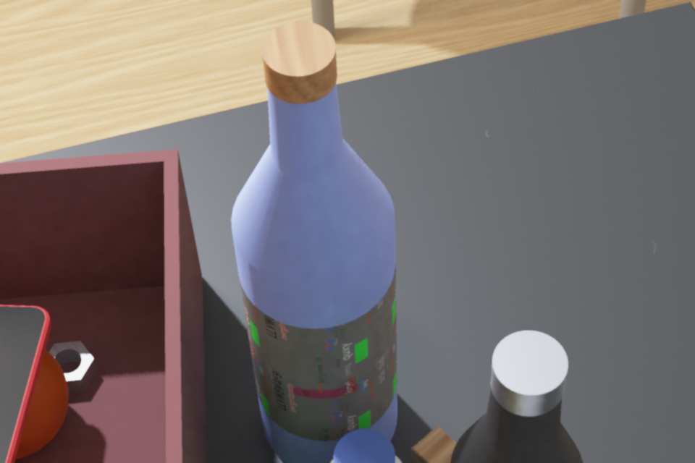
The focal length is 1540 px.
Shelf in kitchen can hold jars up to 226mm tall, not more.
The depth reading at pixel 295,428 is 808mm.
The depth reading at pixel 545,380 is 609mm.
